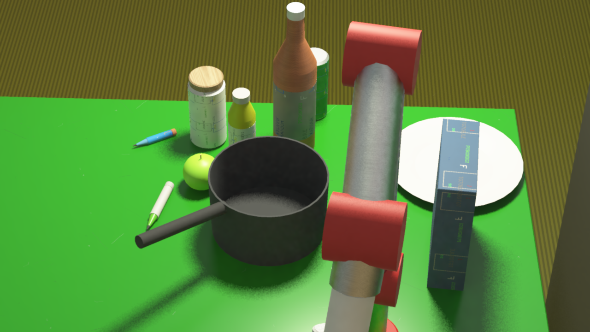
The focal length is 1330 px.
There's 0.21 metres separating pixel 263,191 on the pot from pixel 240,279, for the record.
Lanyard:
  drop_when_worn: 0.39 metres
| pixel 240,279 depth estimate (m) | 2.17 |
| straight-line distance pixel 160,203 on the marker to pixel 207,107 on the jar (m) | 0.19 |
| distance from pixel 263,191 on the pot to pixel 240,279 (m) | 0.21 |
